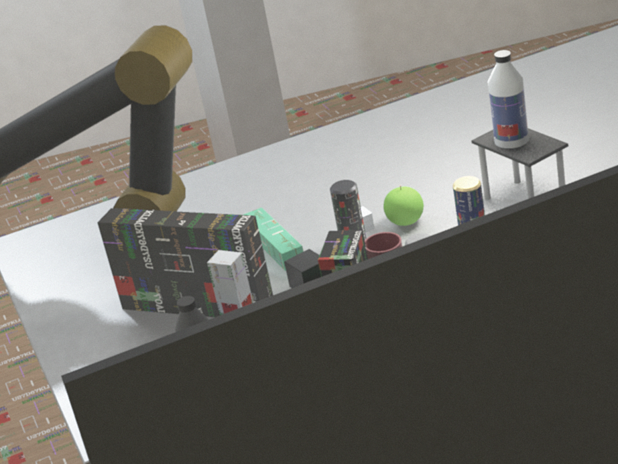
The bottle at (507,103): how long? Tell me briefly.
Roughly 0.19 metres.
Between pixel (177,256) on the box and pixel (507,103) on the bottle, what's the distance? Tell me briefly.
Close to 0.68 metres.
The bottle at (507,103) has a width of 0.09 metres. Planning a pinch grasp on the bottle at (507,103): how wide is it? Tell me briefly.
According to the information above, 0.09 metres.
